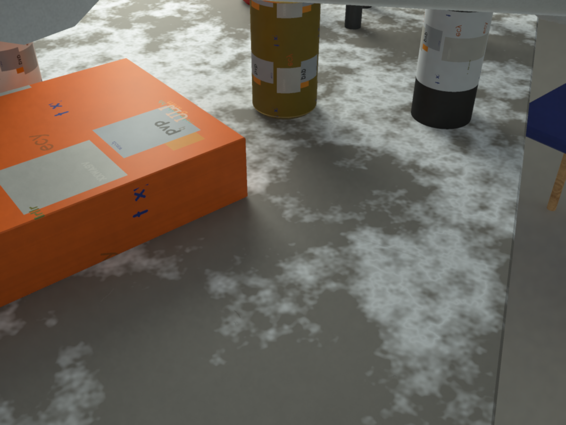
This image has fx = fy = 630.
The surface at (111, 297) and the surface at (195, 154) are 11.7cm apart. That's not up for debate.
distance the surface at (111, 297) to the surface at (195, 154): 11.7cm.
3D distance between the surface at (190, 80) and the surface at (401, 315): 38.8cm.
